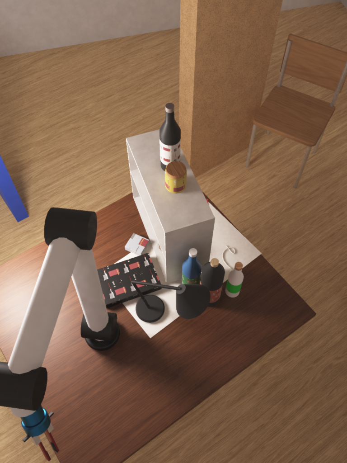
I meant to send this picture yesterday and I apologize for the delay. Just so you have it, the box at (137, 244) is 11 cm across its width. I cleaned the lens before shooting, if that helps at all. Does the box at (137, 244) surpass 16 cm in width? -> No
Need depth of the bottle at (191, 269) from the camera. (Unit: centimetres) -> 232
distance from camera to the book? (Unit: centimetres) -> 255
